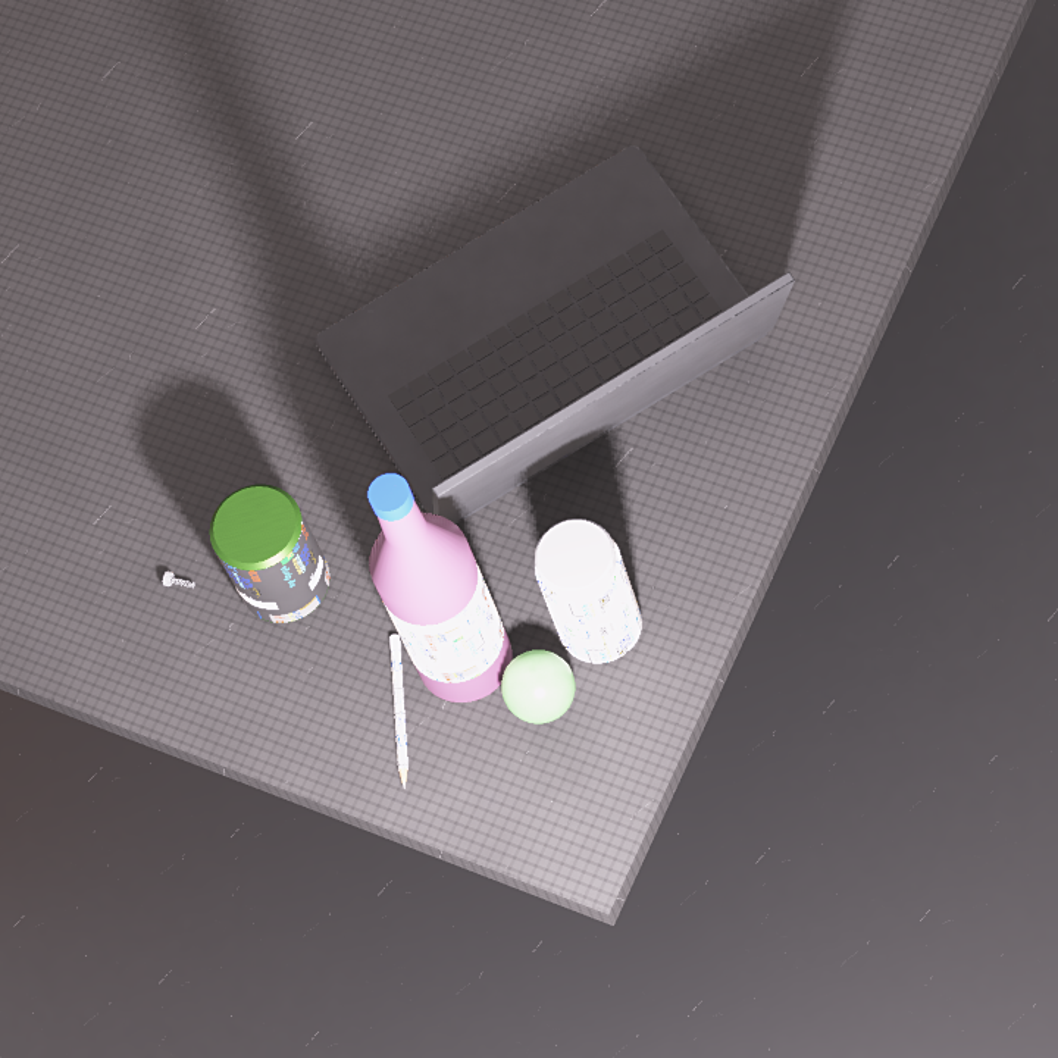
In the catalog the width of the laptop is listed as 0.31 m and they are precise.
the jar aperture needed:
0.06 m.
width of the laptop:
0.31 m.
